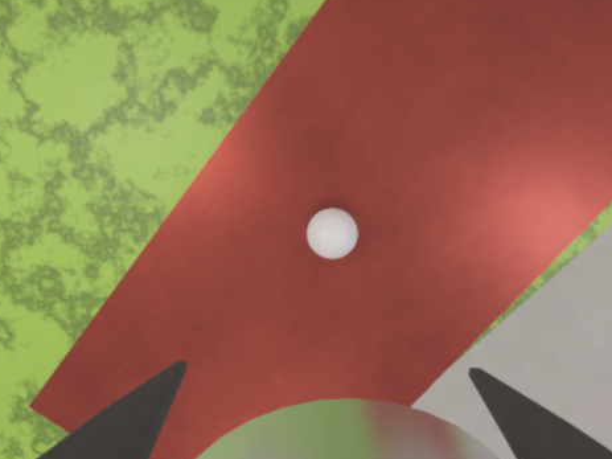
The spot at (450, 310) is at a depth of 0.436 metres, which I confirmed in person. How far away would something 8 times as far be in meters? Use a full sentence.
That would be 3.488 metres.
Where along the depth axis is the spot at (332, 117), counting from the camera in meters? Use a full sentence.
The spot at (332, 117) has a depth from the camera of 0.397 metres.
